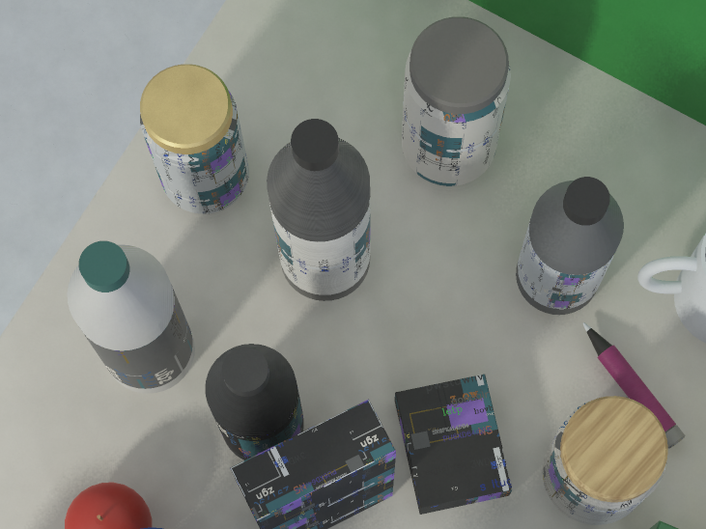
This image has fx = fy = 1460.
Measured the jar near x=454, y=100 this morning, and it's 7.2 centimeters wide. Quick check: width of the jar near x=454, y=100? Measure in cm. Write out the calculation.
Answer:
Actual size = 7.2 cm (from the question)
No estimate is needed, so the answer is 7.2 cm.
